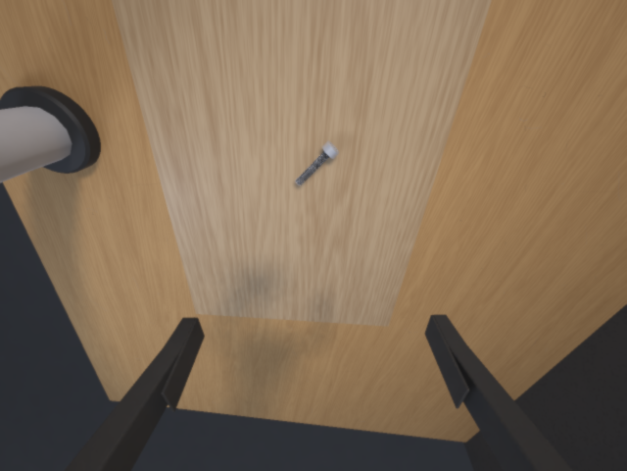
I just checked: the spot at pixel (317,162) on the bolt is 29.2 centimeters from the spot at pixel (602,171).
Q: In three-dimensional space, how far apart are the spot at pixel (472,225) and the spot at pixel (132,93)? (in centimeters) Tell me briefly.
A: 38.1 centimeters
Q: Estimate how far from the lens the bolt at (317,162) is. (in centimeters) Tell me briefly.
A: Depth: 26.3 centimeters.
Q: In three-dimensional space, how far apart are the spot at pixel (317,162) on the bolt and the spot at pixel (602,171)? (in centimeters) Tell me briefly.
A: 29.2 centimeters
